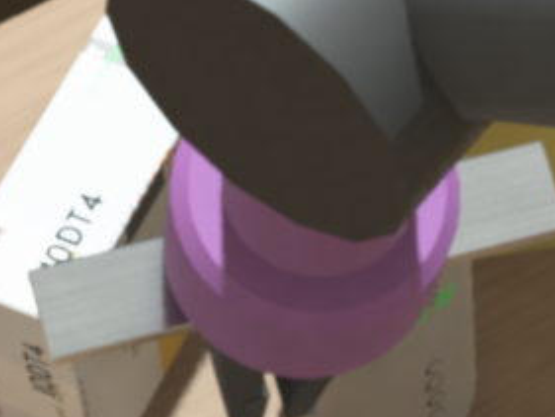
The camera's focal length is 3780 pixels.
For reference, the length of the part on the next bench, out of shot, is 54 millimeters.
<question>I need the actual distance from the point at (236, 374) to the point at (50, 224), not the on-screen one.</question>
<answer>roughly 103 millimeters</answer>
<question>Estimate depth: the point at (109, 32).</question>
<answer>Roughly 1015 millimeters.</answer>
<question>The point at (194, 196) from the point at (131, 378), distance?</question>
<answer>~230 millimeters</answer>
